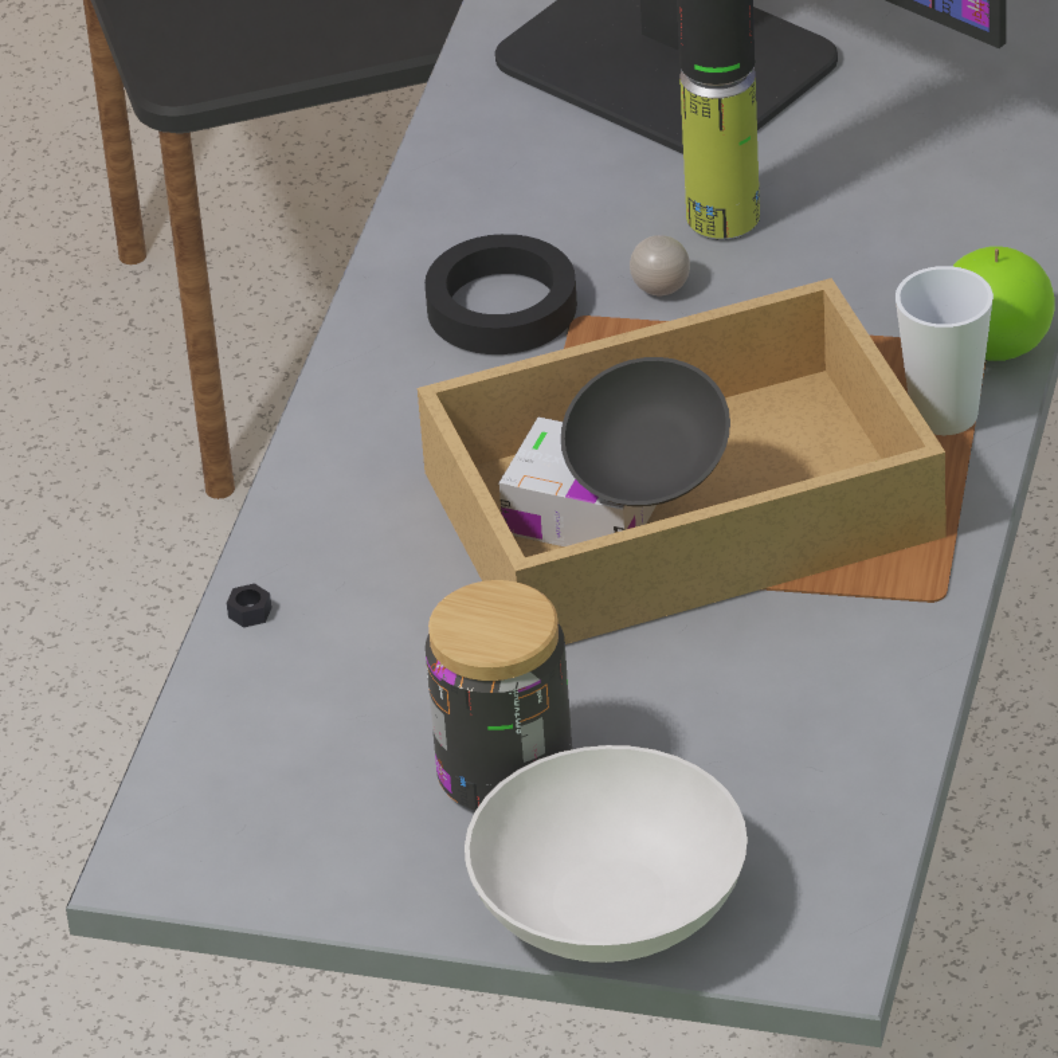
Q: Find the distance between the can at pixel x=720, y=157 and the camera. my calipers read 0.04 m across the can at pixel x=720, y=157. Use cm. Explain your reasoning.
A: Physical size = 4.0 cm (your figure)
Endpoints: (684, 156), (758, 153)
Size in the image = sqrt((758 - 684)^2 + (156 - 153)^2) = 74 px
Focal length ≈ 5050 px
Depth = focal length * physical size / size in the image = 5050 * 4.0 / 74 = 273.0 cm
